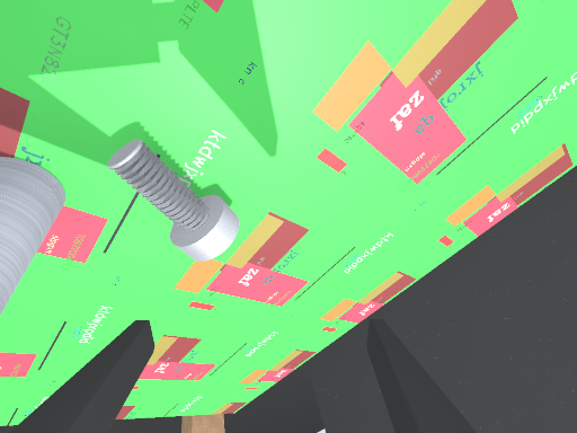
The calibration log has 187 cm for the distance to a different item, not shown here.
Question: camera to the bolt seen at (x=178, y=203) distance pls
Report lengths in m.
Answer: 0.143

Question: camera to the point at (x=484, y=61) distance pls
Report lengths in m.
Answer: 0.161

